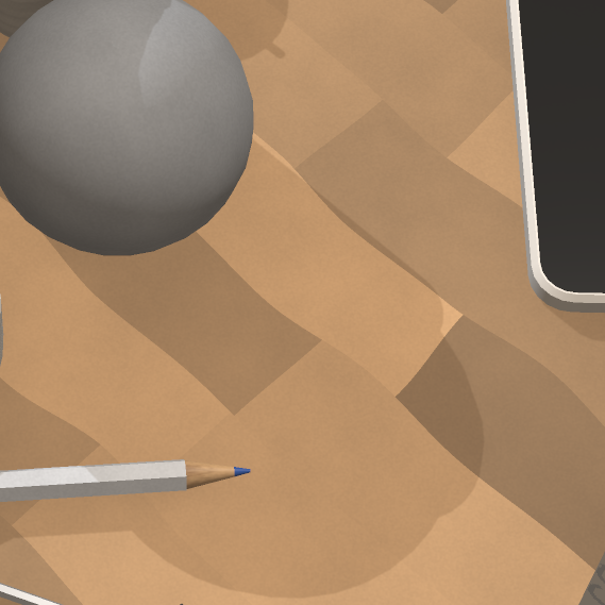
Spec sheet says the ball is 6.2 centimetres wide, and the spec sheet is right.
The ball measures 6.2 centimetres across.
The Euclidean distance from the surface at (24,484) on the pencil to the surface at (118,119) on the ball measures 8.5 centimetres.
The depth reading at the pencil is 52.3 centimetres.
